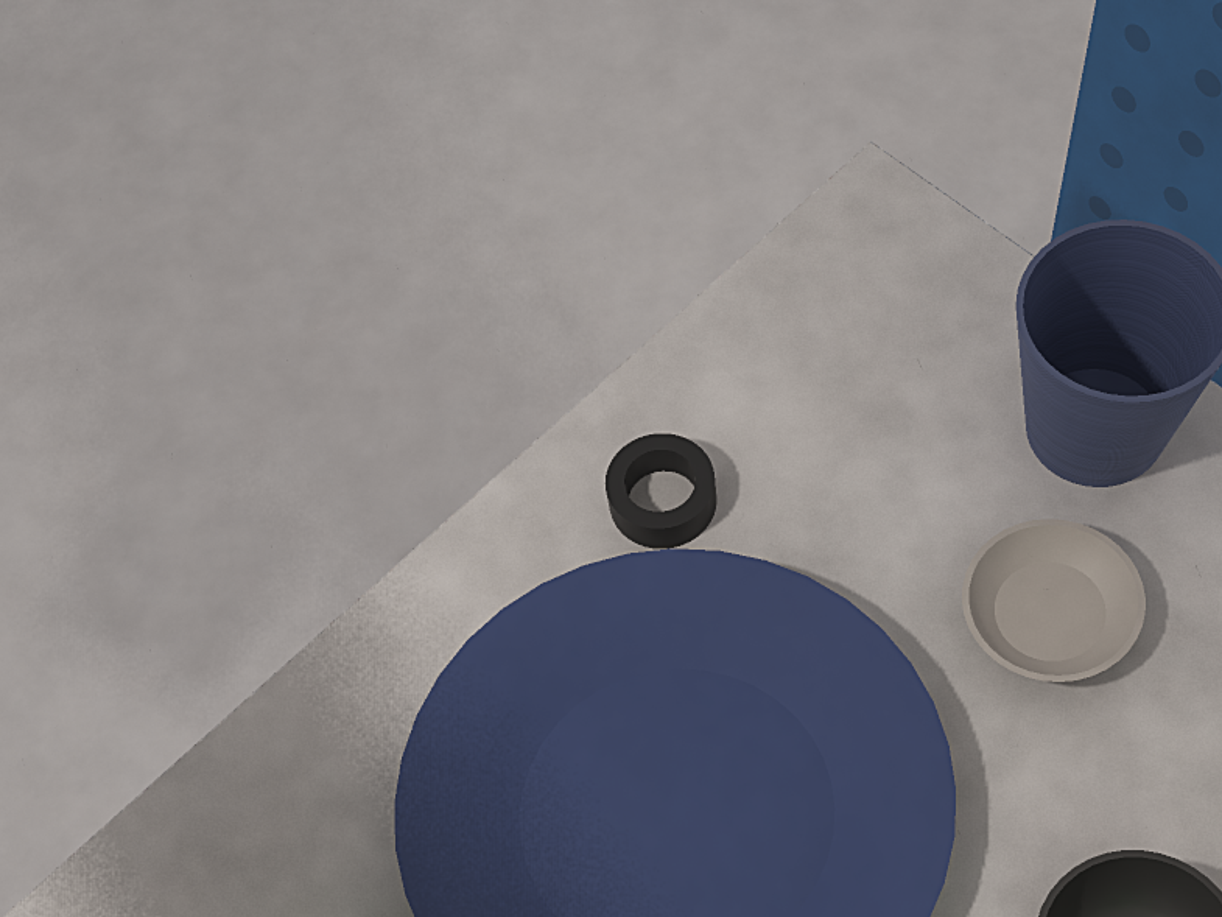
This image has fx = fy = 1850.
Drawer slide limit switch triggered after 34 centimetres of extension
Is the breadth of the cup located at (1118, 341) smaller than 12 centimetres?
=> yes
